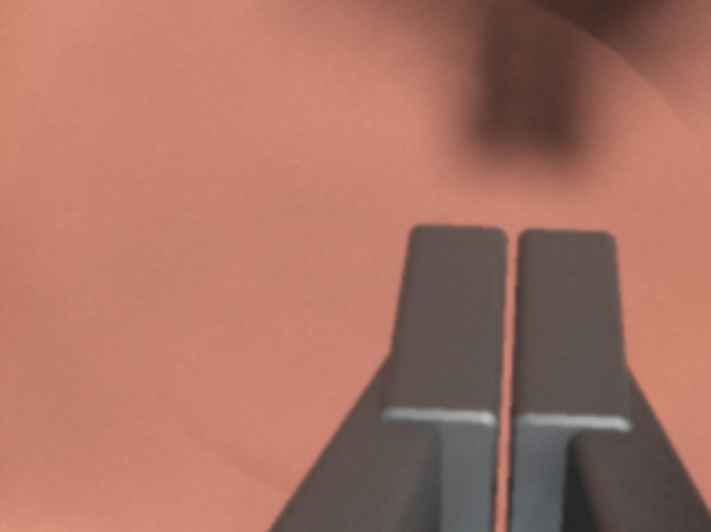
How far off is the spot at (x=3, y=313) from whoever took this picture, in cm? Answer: 17.1cm.
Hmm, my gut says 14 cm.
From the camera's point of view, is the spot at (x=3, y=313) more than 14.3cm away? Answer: Yep.
